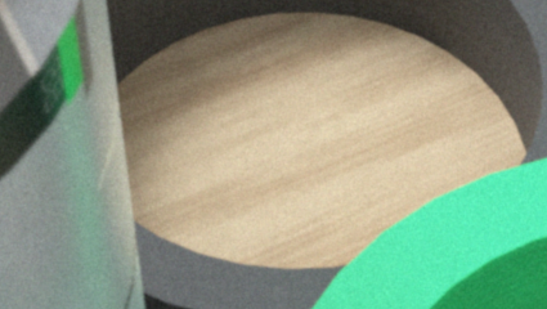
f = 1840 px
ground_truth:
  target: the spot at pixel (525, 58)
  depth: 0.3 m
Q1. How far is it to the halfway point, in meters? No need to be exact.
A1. It works out to 0.15 m.

